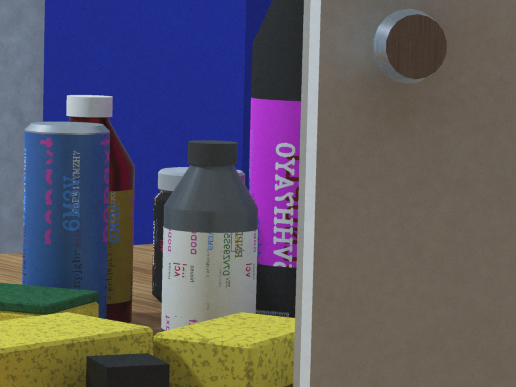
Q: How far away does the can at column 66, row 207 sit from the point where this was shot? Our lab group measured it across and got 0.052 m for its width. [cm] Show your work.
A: True size = 5.2 cm (as stated)
Endpoints: (23, 219), (107, 220)
Size in pixels = sqrt((107 - 23)**2 + (220 - 219)**2) = 84 px
Focal length ~ 1960 px
Distance from the camera = focal length * true size / size in pixels = 1960 * 5.2 / 84 = 121.3 cm
